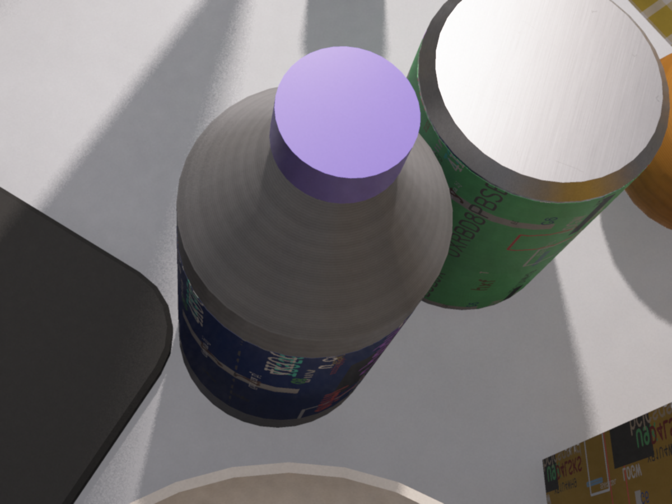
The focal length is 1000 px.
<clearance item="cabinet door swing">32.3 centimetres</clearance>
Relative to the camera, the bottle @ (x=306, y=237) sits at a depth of 22 centimetres.
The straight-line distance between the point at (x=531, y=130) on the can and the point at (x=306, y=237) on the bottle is 8.5 centimetres.
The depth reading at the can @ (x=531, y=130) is 27.3 centimetres.
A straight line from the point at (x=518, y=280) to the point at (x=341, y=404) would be 7.5 centimetres long.
